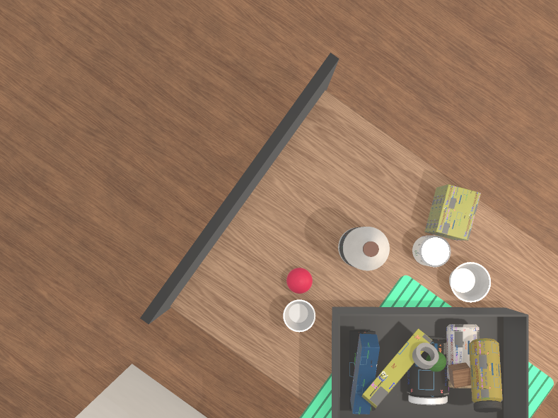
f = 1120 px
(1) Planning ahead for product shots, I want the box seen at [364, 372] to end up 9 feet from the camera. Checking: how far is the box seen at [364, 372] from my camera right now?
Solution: 7.6 feet
